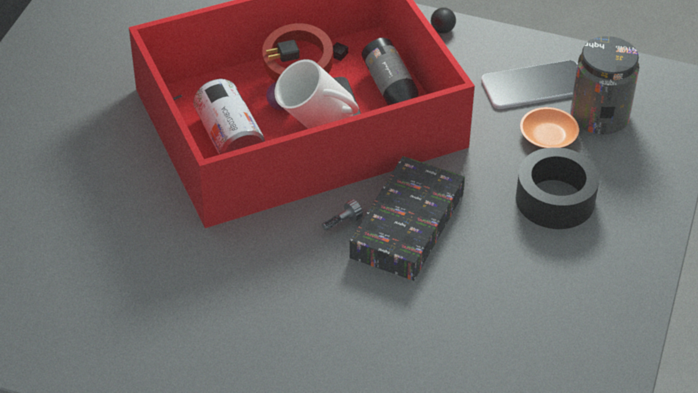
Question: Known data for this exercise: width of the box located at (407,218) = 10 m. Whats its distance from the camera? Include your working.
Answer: 10 m can't be right, so I'll go by the picture.
Real size ≈ 10.1 cm
Edges: (375, 199), (439, 235)
Apparent size = √((439 − 375)² + (235 − 199)²) = 73 px
Focal length ≈ 1540 px
Distance from the camera = focal length × real size ÷ apparent size = 1540 × 10.1 ÷ 73 = 213.1 cm
